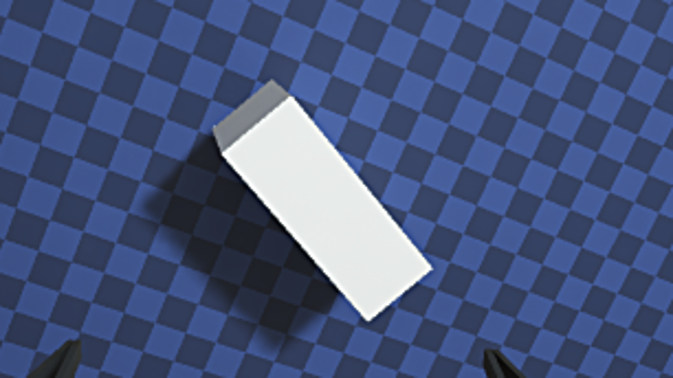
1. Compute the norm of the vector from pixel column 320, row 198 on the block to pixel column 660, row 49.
15.6cm
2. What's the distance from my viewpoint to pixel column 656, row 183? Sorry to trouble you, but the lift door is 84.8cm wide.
33.3cm
